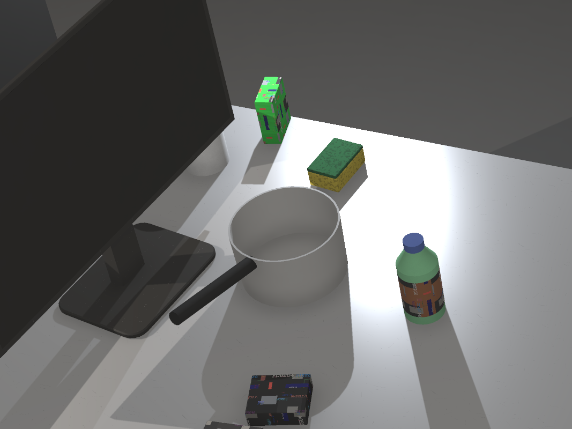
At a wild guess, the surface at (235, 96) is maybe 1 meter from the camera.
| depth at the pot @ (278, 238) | 2.73 meters |
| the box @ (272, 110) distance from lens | 2.87 meters |
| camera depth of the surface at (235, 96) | 4.09 meters |
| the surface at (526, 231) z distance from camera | 2.65 meters |
